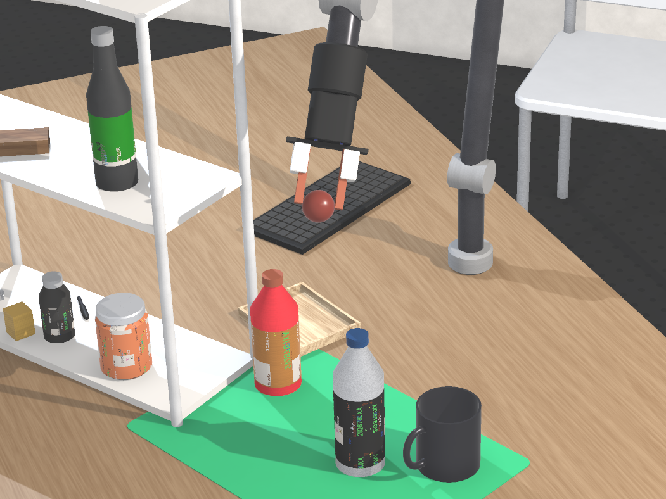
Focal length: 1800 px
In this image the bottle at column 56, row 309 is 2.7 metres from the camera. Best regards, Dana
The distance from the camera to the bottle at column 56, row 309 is 2.7 metres.
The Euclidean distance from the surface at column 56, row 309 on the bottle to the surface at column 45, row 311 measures 0.02 metres.
